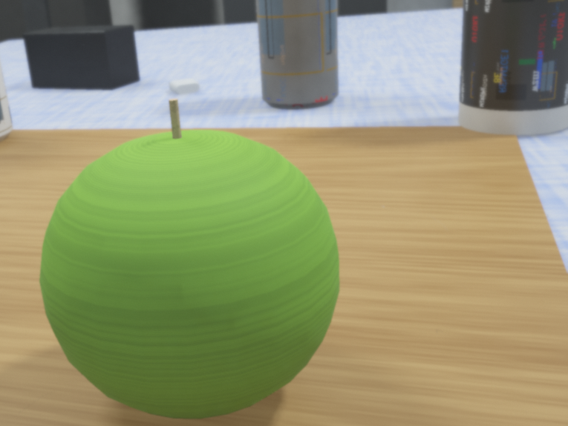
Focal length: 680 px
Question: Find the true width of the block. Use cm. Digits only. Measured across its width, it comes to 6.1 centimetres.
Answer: 6.1

